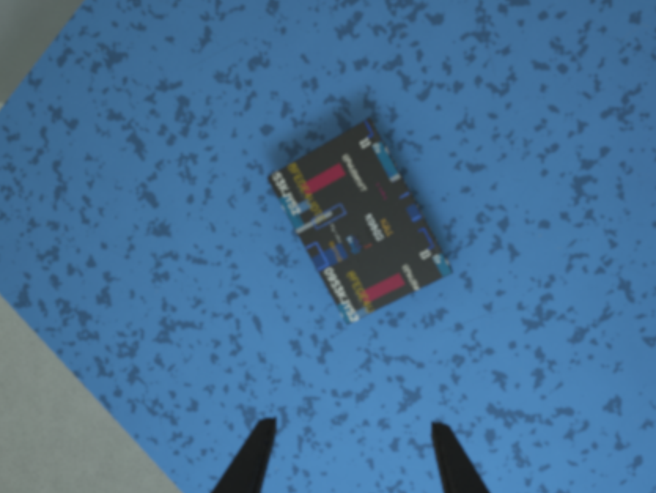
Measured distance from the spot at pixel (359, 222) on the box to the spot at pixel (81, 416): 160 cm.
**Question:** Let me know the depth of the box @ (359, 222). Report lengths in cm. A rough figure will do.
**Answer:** Depth: 37 cm.

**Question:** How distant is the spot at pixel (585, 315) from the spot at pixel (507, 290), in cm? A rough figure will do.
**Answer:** It comes to 7 cm.

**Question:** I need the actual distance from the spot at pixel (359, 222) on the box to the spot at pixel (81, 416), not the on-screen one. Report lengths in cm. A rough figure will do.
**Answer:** I get 160 cm.

